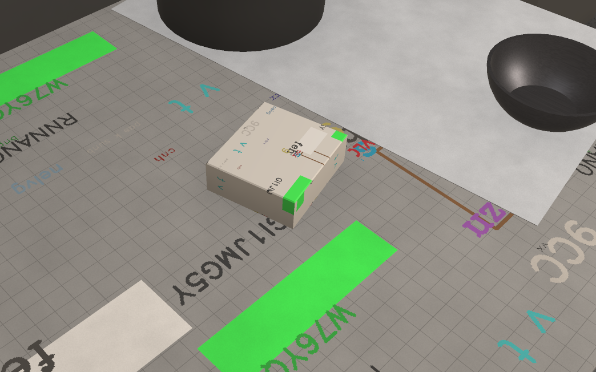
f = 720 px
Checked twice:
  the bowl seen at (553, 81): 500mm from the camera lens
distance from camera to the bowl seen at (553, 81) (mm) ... 500
